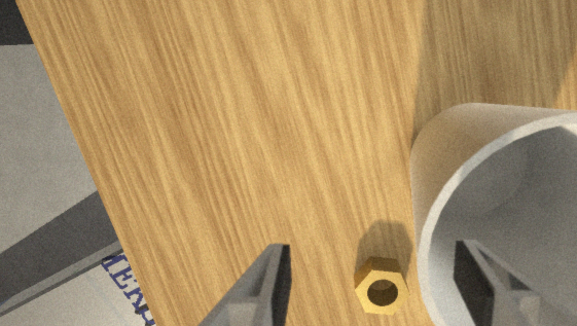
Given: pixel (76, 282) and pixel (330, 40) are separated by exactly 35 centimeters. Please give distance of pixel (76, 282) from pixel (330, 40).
35 centimeters.
